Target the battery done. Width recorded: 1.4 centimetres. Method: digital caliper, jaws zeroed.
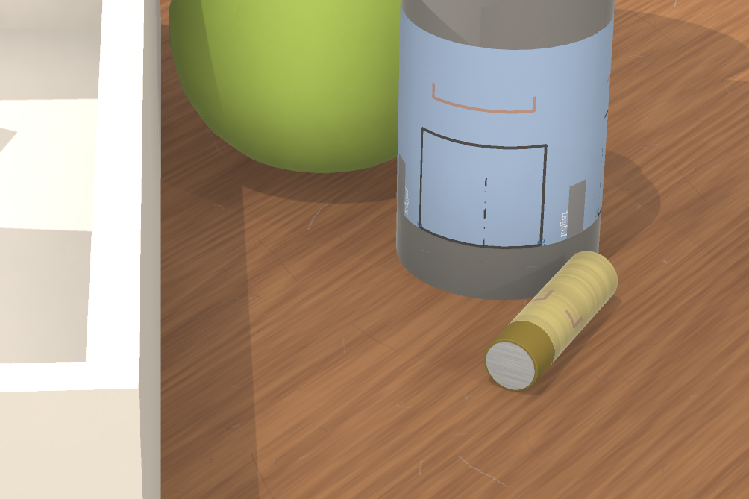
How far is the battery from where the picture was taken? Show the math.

Physical size = 1.4 cm (as stated)
Edge pixels: (530, 301), (572, 339)
Size in pixels = sqrt((572 - 530)^2 + (339 - 301)^2) = 57 px
Focal length: about 2660 px
Distance from the camera = focal length * physical size / size in pixels = 2660 * 1.4 / 57 = 65.3 cm
